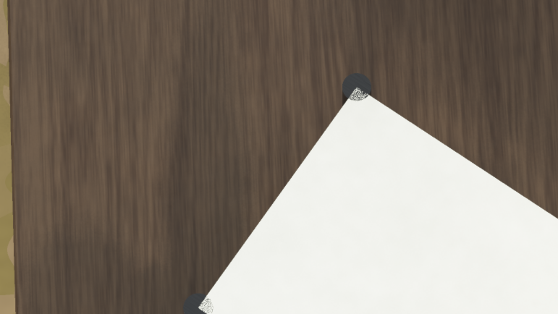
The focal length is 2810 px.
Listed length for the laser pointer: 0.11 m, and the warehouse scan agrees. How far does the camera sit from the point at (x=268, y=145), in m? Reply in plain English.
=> In camera coordinates, the point at (x=268, y=145) has a depth of 1.91 m.
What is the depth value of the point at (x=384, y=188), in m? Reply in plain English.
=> The camera is separated from the point at (x=384, y=188) by 1.72 m.
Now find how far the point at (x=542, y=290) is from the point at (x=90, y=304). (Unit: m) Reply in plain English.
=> The straight-line distance between the point at (x=90, y=304) and the point at (x=542, y=290) is 0.34 m.
